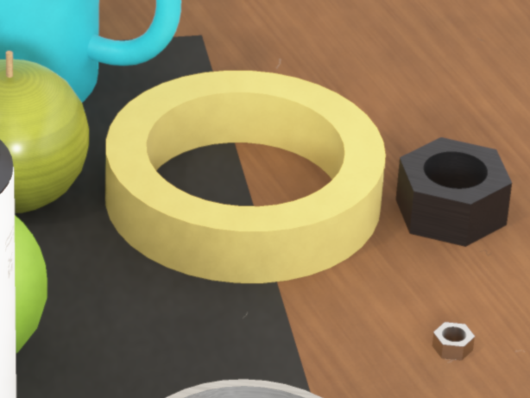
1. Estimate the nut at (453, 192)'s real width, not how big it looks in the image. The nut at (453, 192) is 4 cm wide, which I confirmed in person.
4 cm
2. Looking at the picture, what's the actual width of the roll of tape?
Roughly 10 cm
